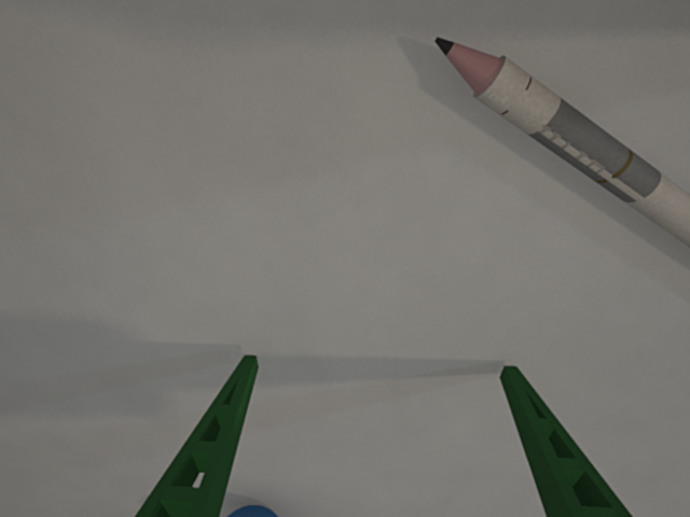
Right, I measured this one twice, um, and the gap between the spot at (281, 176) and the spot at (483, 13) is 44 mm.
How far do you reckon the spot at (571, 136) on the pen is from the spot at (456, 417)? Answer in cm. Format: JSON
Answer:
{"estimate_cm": 8.8}
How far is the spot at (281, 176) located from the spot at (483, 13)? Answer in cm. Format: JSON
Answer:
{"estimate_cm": 4.4}
